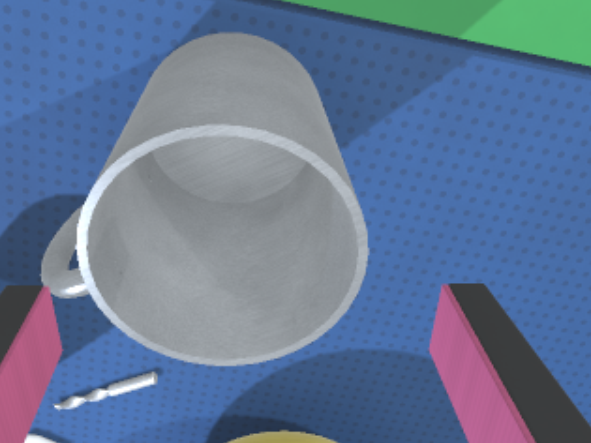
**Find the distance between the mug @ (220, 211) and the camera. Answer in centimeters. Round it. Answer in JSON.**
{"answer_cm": 26}

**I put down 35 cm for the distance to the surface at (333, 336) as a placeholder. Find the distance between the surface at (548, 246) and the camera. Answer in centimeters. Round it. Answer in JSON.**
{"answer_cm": 31}

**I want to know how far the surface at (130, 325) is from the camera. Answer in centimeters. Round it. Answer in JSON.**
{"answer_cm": 17}

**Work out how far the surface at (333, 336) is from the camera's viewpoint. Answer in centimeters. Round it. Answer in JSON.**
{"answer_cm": 33}

